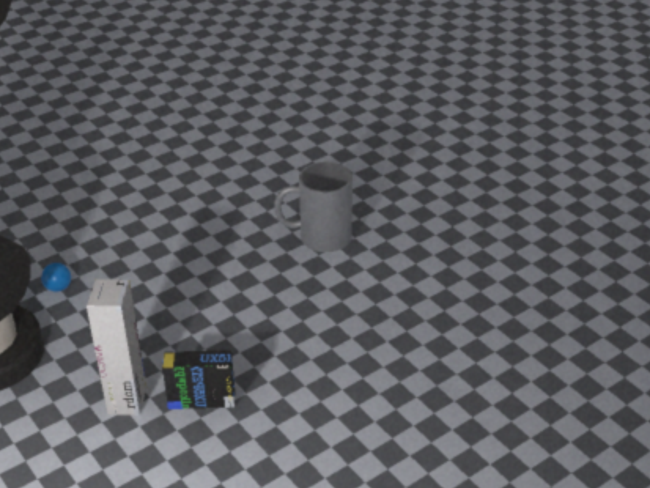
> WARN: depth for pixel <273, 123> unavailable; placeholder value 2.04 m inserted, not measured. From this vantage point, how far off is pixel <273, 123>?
1.83 m
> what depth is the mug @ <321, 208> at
1.51 m
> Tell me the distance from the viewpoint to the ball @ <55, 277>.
1.47 m
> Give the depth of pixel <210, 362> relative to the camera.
1.29 m
